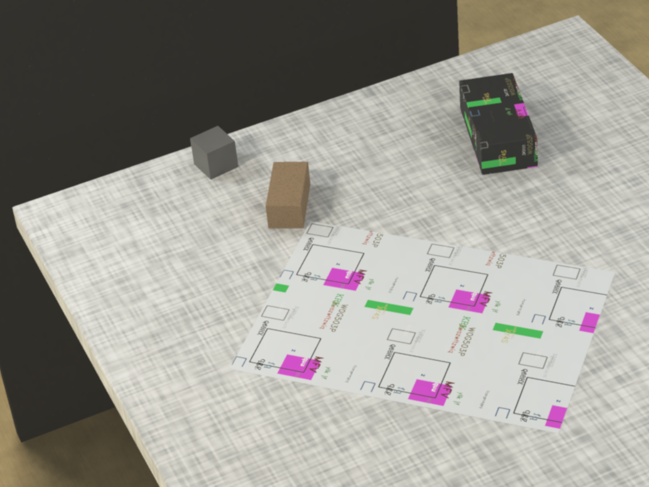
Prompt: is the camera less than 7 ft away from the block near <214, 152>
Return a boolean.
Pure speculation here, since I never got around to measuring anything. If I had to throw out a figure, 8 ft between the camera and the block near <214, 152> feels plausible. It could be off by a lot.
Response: True

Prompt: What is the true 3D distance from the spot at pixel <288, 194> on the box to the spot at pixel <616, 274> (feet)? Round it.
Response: 1 ft

